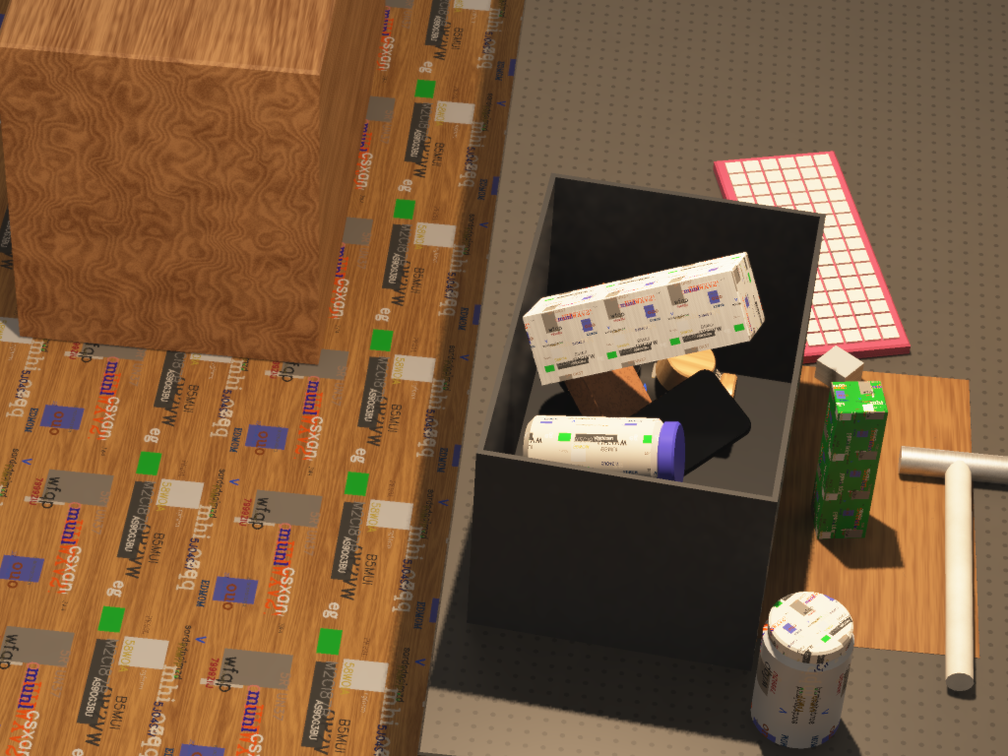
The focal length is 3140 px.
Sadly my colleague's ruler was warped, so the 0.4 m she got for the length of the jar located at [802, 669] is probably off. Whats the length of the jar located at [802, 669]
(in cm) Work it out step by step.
Depth ≈ 272.0 cm
Endpoints: (791, 747), (815, 593)
Size in pixels = sqrt((815 - 791)^2 + (747 - 593)^2) = 156 px
True size = depth * size in pixels / focal length = 272.0 * 156 / 3140 = 13.5 cm
